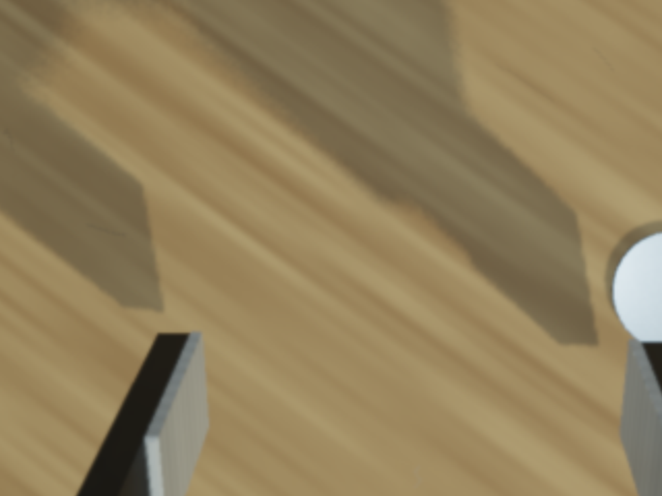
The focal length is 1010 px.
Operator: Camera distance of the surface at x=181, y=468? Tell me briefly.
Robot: About 138 mm.
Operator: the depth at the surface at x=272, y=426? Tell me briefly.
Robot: Looks like 171 mm.
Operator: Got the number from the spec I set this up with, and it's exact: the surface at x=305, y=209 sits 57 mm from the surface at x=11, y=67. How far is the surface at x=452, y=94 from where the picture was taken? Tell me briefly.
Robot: That's 165 mm.
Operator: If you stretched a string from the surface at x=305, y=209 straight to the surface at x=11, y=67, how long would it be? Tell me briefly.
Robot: 57 mm, as you mentioned.
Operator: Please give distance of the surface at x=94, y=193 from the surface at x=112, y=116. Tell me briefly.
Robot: I get 13 mm.
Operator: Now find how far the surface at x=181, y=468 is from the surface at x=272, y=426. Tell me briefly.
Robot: It comes to 35 mm.
